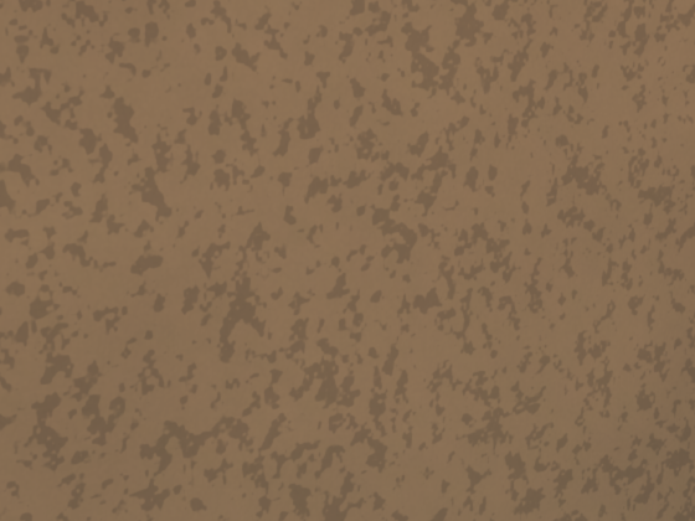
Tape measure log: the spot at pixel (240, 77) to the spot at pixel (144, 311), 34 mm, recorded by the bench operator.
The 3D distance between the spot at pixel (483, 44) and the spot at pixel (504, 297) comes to 41 mm.
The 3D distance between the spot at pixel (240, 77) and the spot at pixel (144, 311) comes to 34 mm.
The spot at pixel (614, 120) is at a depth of 303 mm.
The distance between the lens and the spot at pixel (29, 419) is 246 mm.
